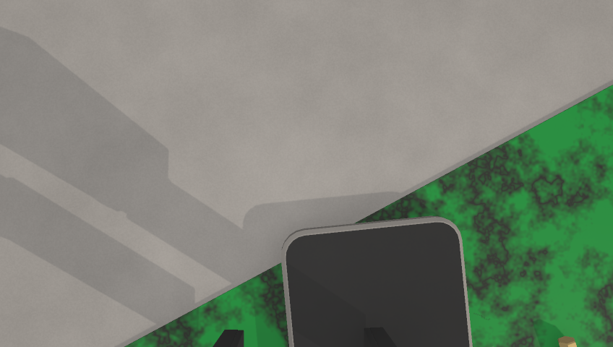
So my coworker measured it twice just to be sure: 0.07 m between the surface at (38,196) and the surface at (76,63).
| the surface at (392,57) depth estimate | 0.2 m |
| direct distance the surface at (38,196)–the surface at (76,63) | 0.07 m |
